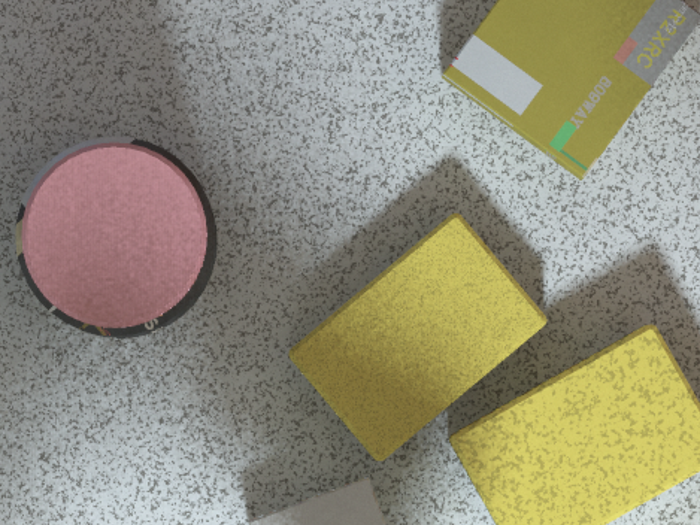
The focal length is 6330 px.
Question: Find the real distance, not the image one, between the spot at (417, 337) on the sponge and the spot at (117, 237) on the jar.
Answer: 0.15 metres

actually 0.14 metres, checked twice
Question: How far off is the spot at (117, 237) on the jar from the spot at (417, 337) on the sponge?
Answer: 0.14 metres

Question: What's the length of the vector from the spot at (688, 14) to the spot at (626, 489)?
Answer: 0.19 metres

